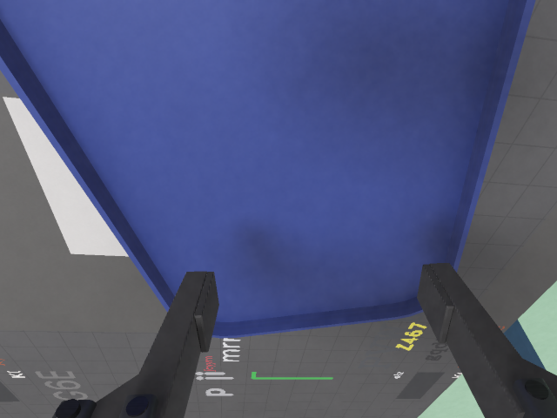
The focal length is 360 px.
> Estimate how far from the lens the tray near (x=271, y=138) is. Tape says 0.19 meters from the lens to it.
0.19 meters
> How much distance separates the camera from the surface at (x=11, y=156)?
About 0.2 meters
